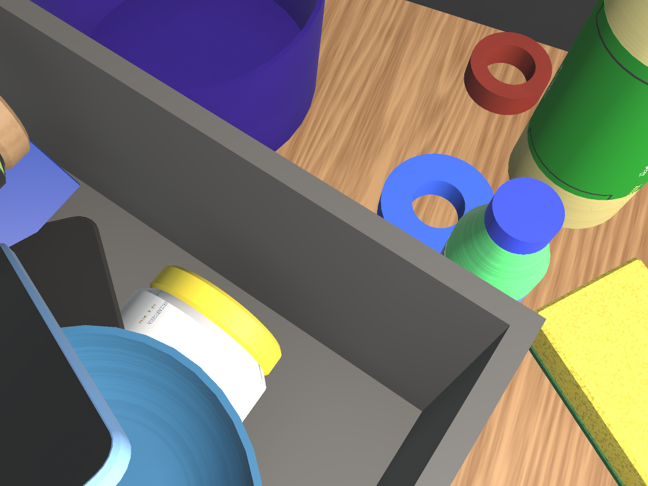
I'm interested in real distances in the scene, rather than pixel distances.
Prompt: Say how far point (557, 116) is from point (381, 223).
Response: around 17.5cm

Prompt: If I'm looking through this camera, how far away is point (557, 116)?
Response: around 38.1cm

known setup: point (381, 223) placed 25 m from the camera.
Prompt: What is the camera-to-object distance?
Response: 25 m can't be right. It looks like about 25.3cm.

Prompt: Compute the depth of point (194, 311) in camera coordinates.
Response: around 32.8cm

